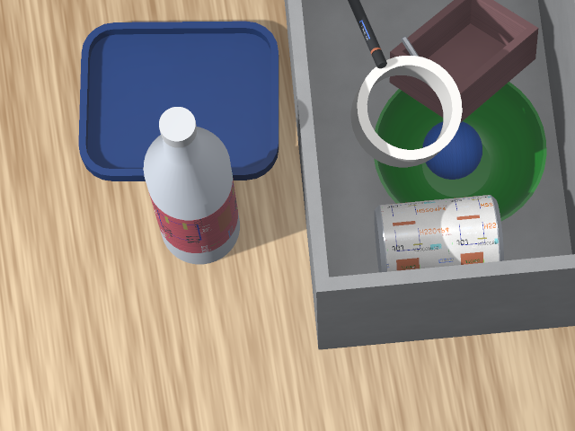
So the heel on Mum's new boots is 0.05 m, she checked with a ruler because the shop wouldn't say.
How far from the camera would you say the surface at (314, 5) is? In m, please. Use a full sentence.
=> Along the camera's viewing axis, the surface at (314, 5) is 2.03 m out.
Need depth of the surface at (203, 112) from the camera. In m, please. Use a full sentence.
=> The distance from the camera to the surface at (203, 112) is 2 m.
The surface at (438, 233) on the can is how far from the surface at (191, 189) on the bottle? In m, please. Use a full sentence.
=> The direct distance between the surface at (191, 189) on the bottle and the surface at (438, 233) on the can works out to 0.23 m.
